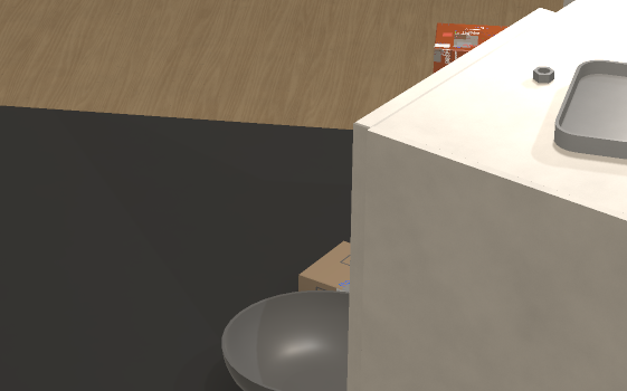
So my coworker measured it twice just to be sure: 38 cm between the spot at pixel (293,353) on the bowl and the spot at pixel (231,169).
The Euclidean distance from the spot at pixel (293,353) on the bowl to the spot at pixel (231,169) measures 38 cm.
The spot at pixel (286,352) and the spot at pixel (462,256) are 71 cm apart.
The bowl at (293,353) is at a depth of 247 cm.
